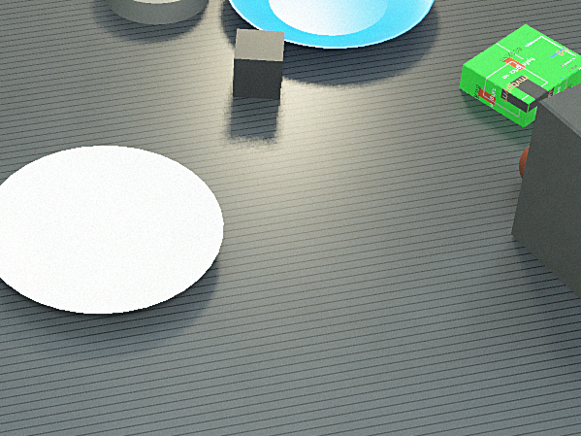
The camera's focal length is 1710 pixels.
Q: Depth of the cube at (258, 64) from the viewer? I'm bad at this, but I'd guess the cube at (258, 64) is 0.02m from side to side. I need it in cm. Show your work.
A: Physical span ≈ 4.2 cm
Edges: (233, 62), (282, 65)
Apparent span = √((282 − 233)² + (65 − 62)²) = 49 px
Depth = focal length × physical span / apparent span = 1710 × 4.2 / 49 = 146.6 cm
